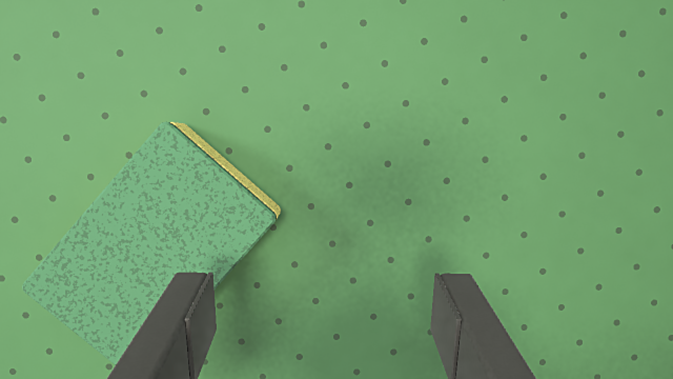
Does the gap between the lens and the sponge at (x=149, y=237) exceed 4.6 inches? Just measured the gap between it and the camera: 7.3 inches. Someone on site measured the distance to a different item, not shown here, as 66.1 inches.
Yes.
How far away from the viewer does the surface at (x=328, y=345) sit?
About 8.5 inches.
